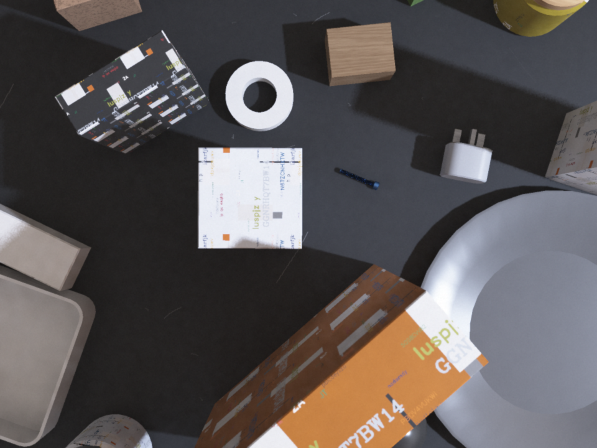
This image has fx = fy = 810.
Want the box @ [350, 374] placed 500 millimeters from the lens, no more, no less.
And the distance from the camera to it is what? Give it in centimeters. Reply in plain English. Relative to the camera, the box @ [350, 374] sits at a depth of 44.5 centimeters.
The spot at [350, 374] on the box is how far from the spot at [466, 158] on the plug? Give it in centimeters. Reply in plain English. A straight line from the spot at [466, 158] on the plug to the spot at [350, 374] on the box would be 32.9 centimeters long.
